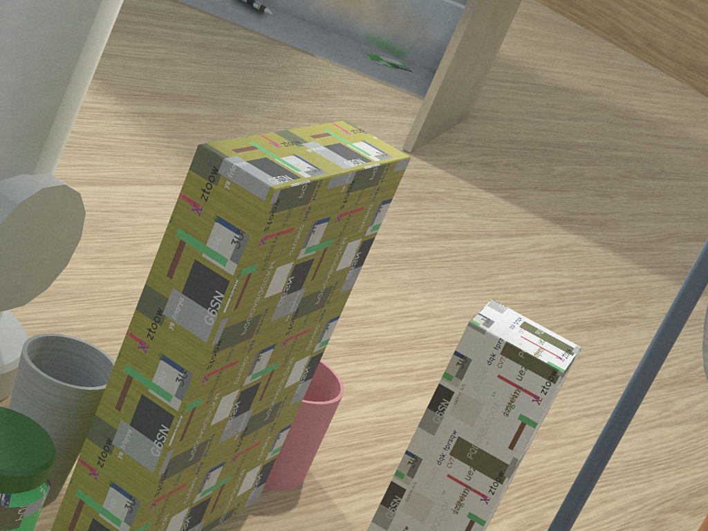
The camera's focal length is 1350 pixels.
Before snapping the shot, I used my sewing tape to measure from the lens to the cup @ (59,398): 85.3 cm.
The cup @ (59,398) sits 85.3 cm from the camera.
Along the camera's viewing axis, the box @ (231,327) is 79.1 cm out.
